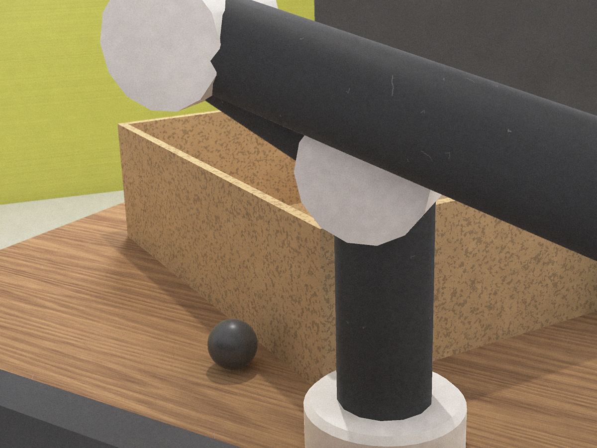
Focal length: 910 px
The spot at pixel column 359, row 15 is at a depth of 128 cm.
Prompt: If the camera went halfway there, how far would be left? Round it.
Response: 64 cm.

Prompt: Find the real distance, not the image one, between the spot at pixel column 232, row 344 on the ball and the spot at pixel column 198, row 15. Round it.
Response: 24 cm.

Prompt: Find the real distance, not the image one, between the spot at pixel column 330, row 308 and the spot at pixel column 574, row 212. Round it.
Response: 25 cm.

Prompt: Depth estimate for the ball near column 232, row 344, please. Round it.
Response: 61 cm.

